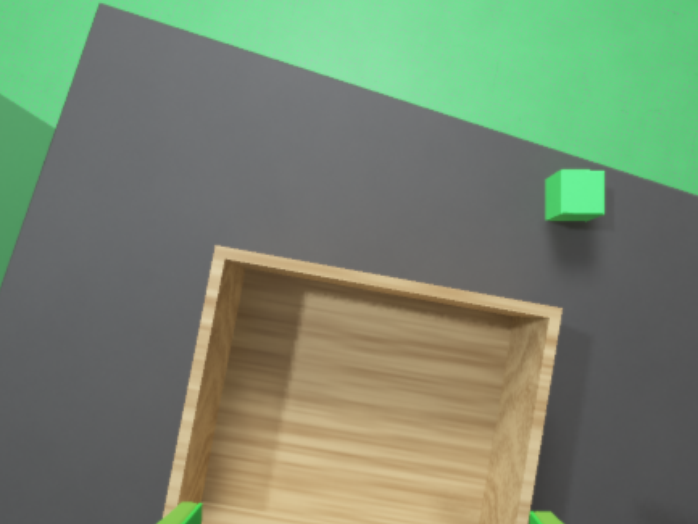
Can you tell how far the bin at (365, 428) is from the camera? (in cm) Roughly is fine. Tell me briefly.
In camera coordinates, the bin at (365, 428) has a depth of 29 centimetres.
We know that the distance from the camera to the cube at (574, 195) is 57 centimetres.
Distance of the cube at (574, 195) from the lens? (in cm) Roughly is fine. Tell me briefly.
In camera coordinates, the cube at (574, 195) has a depth of 57 centimetres.
